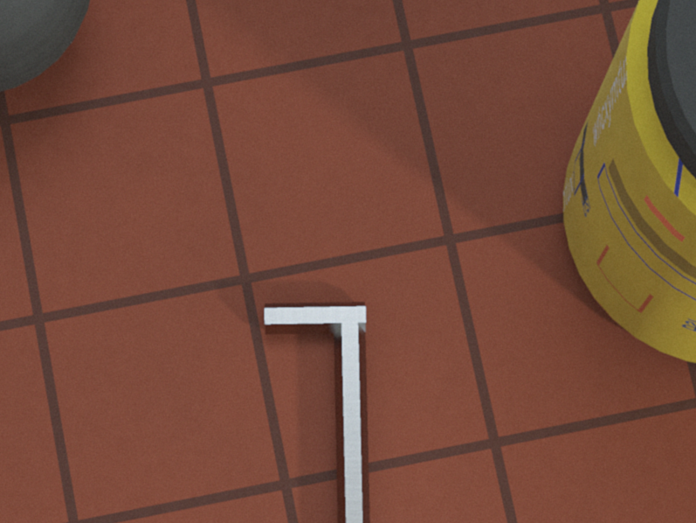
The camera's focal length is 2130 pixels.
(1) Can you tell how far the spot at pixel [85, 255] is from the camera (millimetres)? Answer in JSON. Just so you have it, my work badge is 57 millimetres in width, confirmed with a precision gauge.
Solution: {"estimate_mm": 588}
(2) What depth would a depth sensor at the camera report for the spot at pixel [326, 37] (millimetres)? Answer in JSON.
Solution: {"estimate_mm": 604}
